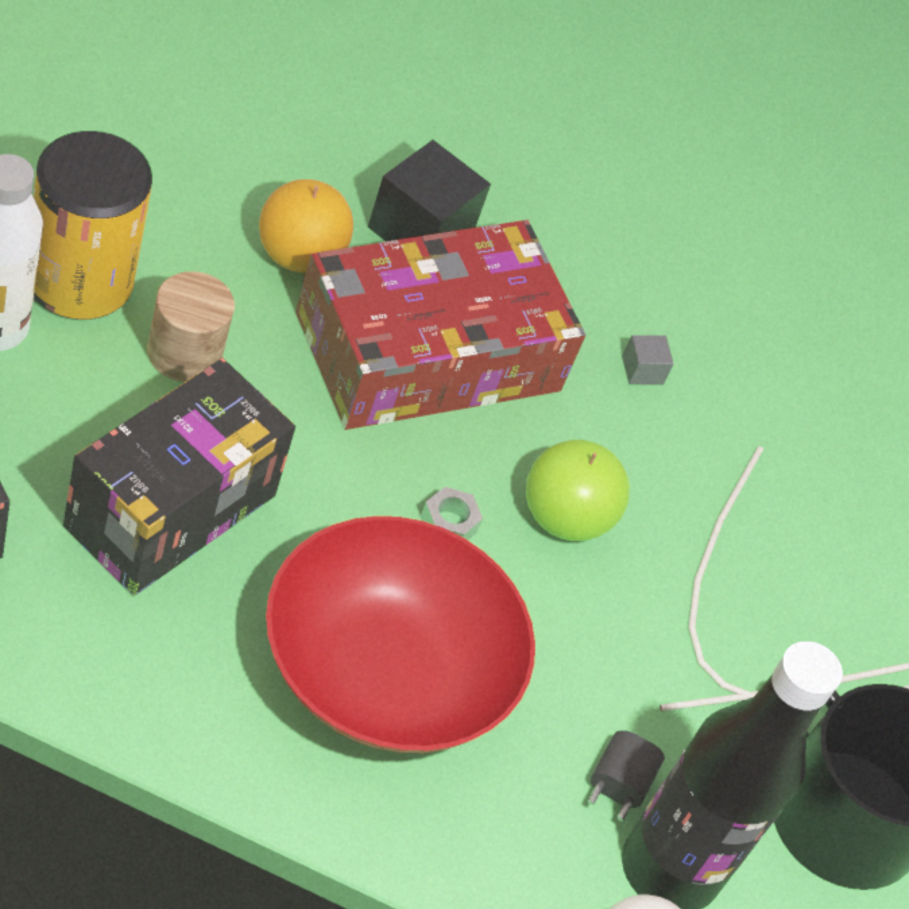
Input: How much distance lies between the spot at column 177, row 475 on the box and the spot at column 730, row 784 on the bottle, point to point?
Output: 0.37 metres
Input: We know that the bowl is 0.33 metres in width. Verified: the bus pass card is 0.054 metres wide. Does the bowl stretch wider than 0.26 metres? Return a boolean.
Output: true
